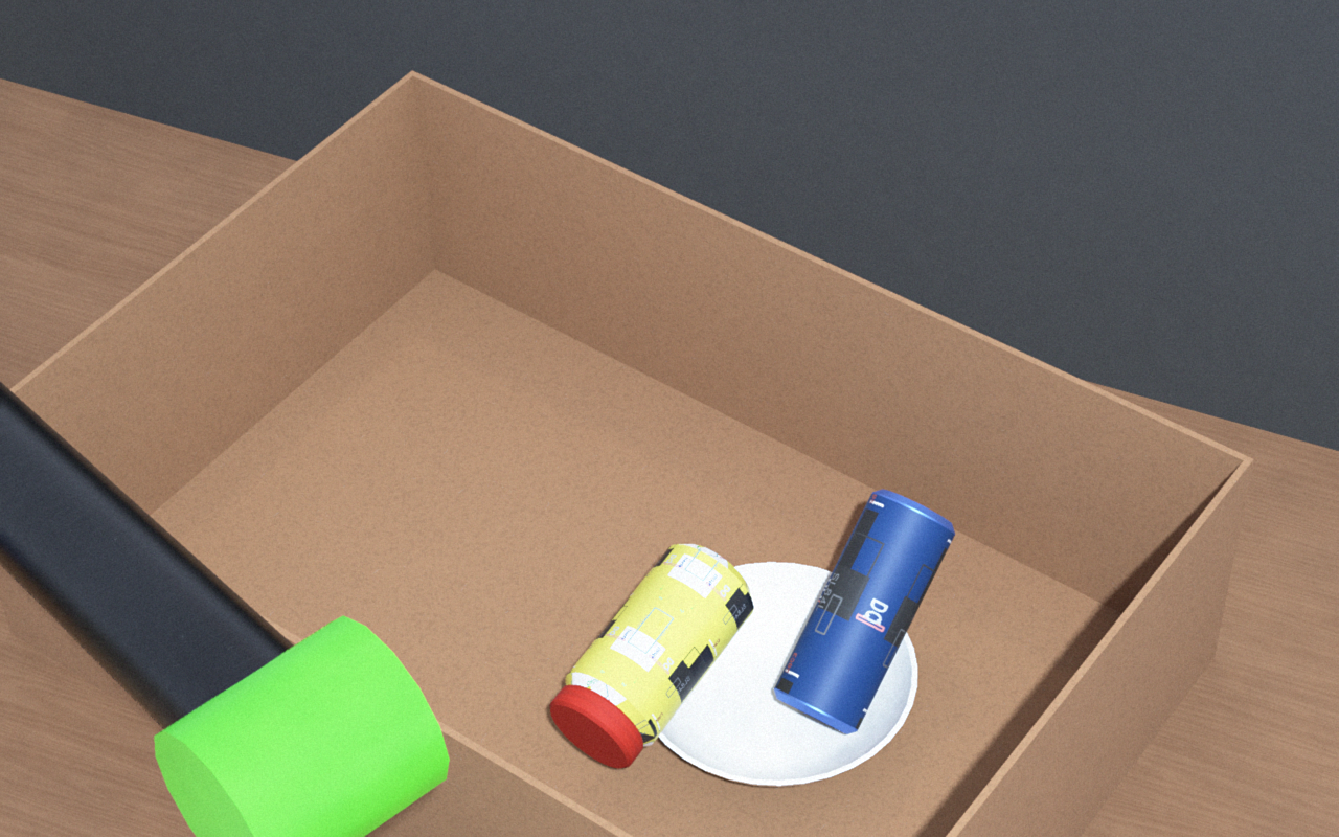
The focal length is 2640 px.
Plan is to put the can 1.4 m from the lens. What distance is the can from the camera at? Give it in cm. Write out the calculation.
True size ~ 5.2 cm
Edge pixels: (823, 589), (906, 630)
Size in pixels = sqrt((906 - 823)**2 + (630 - 589)**2) = 93 px
Depth = focal length * true size / size in pixels = 2640 * 5.2 / 93 = 147.6 cm
